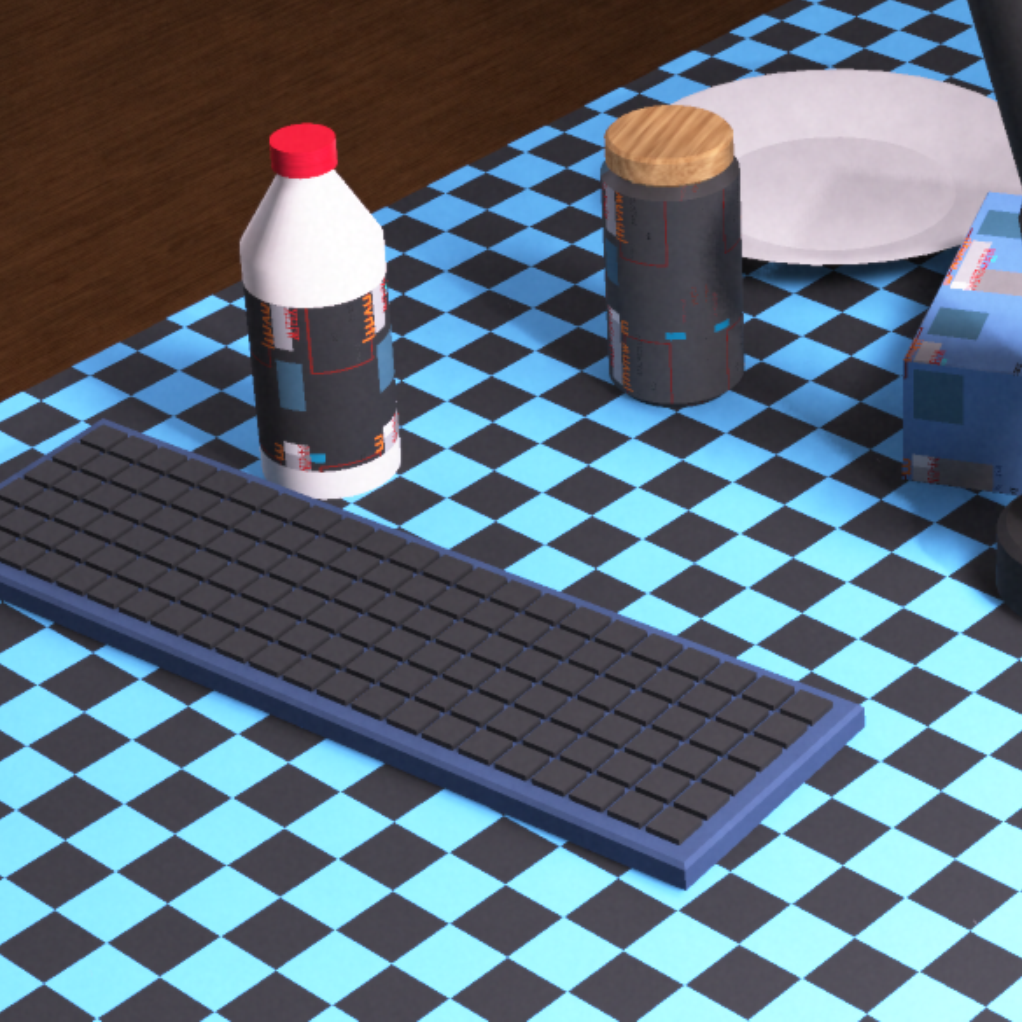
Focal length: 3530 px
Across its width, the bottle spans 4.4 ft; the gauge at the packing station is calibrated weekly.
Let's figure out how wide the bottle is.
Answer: About 0.2 ft, going by the photo. Is 4.4 ft a typo?
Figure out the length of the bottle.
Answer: 0.6 ft
